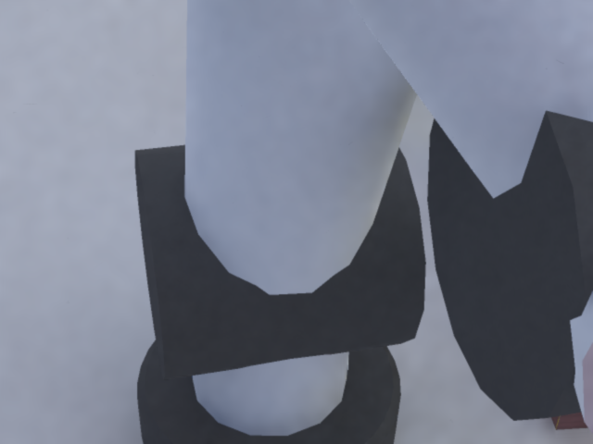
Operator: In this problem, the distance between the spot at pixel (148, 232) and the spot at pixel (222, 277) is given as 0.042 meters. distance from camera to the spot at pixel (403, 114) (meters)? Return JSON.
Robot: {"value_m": 0.376}
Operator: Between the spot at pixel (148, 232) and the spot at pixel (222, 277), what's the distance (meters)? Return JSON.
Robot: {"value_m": 0.042}
